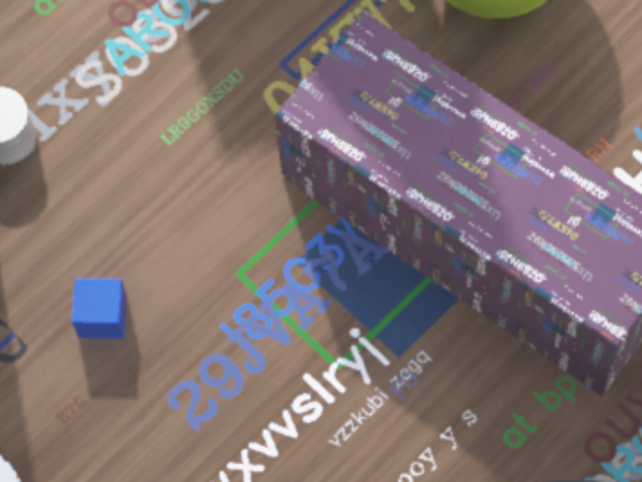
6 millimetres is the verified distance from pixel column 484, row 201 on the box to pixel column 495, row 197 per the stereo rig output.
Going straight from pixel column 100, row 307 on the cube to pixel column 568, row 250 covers 255 millimetres.
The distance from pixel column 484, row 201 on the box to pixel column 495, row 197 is 6 millimetres.
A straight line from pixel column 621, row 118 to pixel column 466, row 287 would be 146 millimetres long.
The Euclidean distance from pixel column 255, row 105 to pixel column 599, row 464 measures 285 millimetres.
